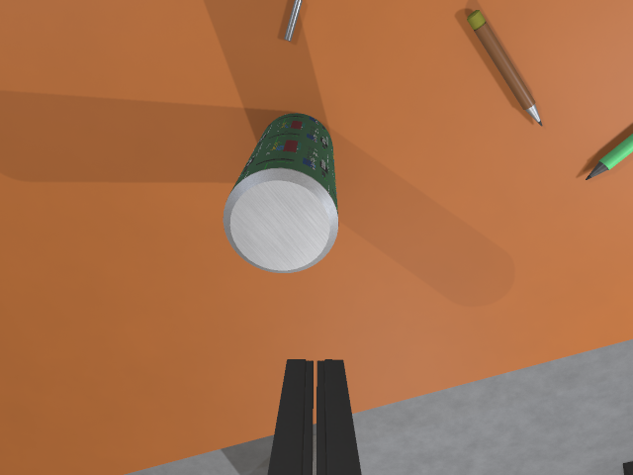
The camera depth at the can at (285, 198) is 183mm.
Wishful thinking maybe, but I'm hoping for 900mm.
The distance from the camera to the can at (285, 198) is 183mm.
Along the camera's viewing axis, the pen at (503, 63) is 272mm out.
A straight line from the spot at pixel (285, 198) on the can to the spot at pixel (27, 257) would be 290mm long.
